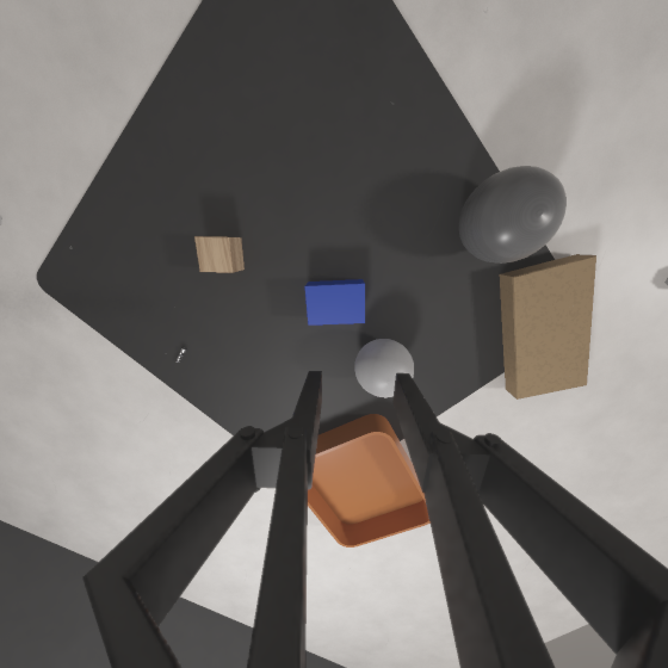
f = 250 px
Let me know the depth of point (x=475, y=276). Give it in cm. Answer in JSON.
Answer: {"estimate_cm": 23.9}
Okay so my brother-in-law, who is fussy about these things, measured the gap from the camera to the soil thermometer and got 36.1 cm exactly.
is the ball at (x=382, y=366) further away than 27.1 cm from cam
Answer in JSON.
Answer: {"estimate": false}
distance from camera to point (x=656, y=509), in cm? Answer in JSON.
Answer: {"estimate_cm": 34.1}
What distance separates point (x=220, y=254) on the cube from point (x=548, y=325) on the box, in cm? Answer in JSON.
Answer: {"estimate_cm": 30.3}
